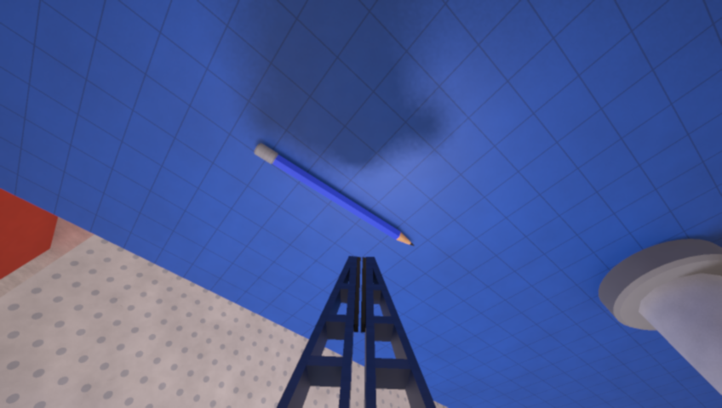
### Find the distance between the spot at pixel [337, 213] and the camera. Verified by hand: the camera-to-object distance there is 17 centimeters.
Depth: 17 centimeters.

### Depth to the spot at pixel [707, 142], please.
13.6 centimeters from the camera.

